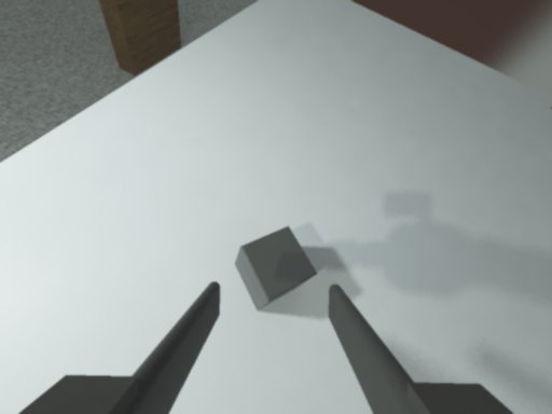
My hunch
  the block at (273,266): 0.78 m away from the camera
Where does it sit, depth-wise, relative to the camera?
0.218 m

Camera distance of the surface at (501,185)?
0.501 m

